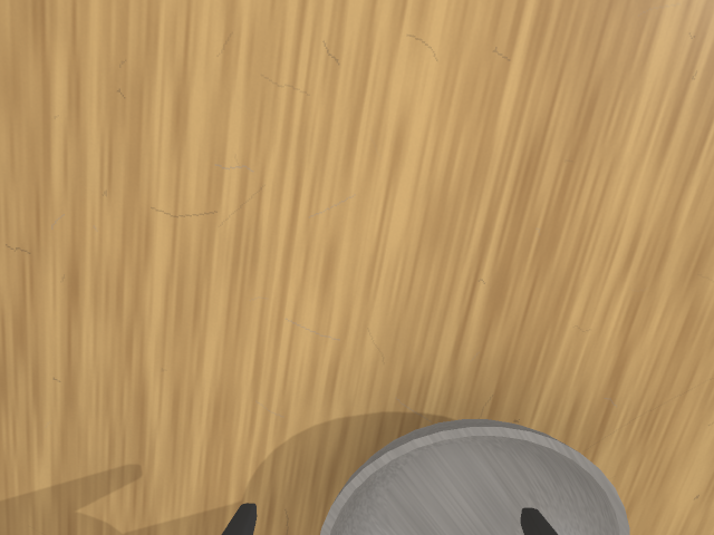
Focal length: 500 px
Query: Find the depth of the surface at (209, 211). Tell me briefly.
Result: Relative to the camera, the surface at (209, 211) sits at a depth of 15.1 centimetres.
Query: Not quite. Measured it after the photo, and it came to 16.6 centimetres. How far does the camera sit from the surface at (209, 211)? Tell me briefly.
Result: The z-distance from the camera to the surface at (209, 211) is 16.6 centimetres.
